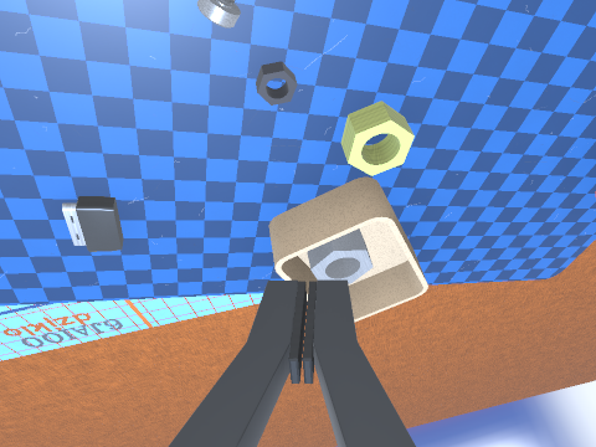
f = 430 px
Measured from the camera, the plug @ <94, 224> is 9.5 inches away.
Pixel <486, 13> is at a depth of 7.5 inches.
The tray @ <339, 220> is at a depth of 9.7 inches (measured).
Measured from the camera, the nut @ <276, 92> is 8 inches away.
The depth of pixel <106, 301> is 12.3 inches.
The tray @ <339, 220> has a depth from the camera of 9.7 inches.
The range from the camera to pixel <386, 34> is 7.5 inches.
